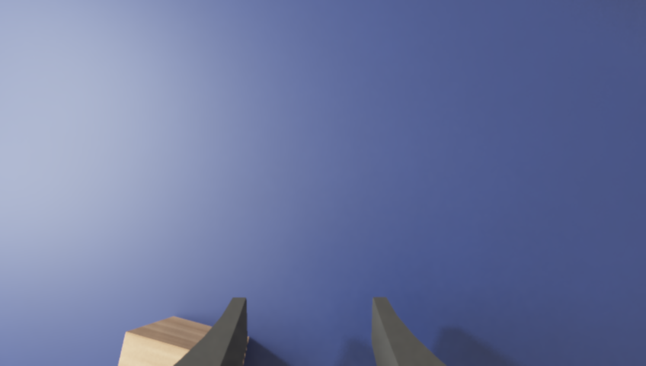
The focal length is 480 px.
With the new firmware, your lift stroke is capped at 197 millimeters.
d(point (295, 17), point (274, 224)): 83 millimeters.
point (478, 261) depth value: 171 millimeters.
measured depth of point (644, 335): 158 millimeters.
